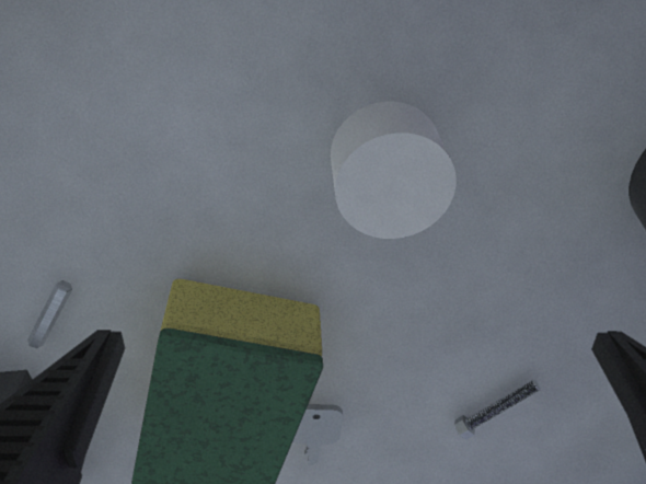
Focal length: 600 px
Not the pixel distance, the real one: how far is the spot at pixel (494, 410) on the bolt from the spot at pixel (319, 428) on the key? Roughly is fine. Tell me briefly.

It's about 9 centimetres.

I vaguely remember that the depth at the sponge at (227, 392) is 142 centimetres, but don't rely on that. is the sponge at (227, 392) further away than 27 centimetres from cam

No.

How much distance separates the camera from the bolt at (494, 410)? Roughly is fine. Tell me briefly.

Roughly 29 centimetres.

